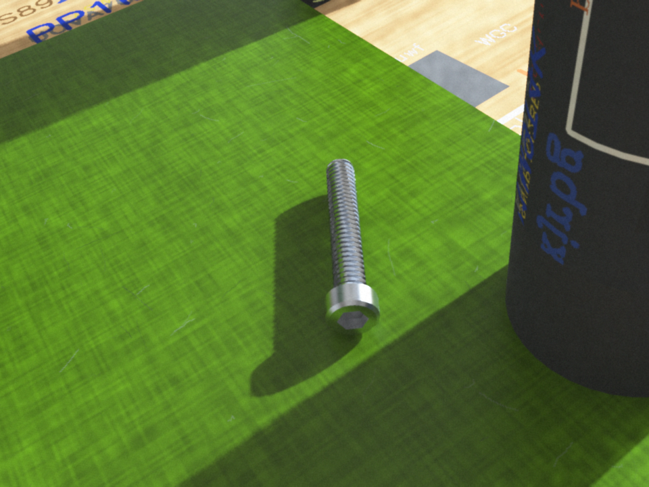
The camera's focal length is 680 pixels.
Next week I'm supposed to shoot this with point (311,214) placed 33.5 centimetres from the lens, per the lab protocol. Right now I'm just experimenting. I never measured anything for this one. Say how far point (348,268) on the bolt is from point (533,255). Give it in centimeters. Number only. 5.6
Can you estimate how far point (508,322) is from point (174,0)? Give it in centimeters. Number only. 26.5
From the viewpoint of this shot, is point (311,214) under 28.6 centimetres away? Yep
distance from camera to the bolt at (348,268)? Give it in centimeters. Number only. 19.9
